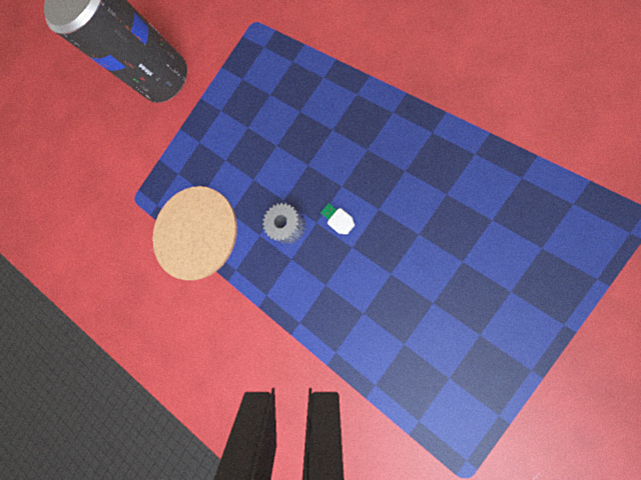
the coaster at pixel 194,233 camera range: 36.7 centimetres.
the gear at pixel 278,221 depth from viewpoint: 33.4 centimetres.
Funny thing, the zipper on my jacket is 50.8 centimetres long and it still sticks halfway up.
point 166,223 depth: 38 centimetres.
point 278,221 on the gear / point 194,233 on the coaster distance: 9.9 centimetres.
